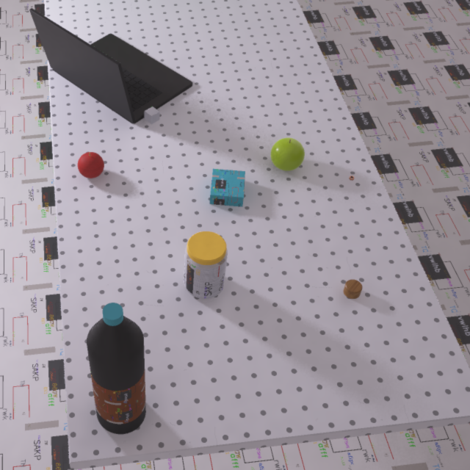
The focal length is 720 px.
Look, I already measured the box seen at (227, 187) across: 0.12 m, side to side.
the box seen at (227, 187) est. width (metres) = 0.12
